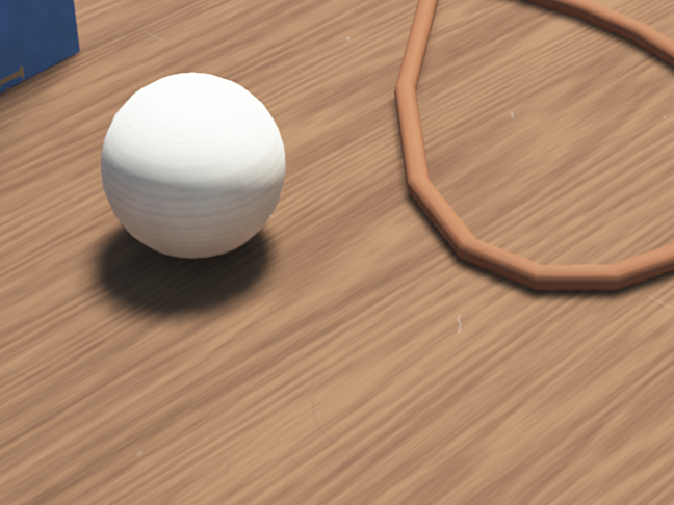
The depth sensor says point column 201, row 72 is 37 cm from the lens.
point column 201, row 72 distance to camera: 37 cm
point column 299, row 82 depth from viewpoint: 36.6 cm
